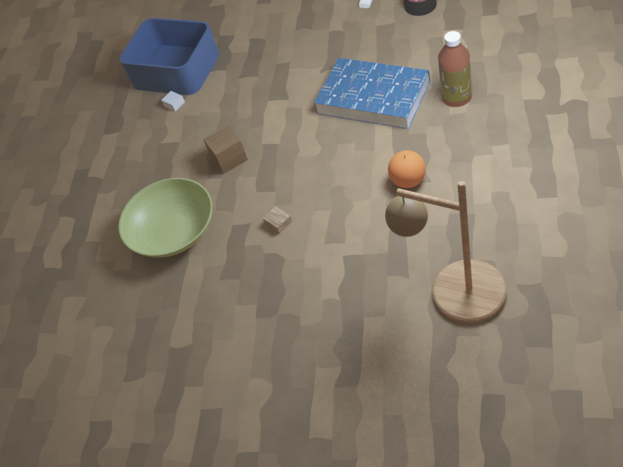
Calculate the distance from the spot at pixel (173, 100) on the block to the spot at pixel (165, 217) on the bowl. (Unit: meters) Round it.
0.3 m
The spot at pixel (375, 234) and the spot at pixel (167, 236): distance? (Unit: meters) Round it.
0.4 m
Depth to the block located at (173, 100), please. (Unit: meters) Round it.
1.9 m
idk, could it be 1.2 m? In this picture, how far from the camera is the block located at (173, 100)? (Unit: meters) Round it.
1.9 m
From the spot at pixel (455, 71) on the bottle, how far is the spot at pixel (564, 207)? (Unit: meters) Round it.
0.3 m
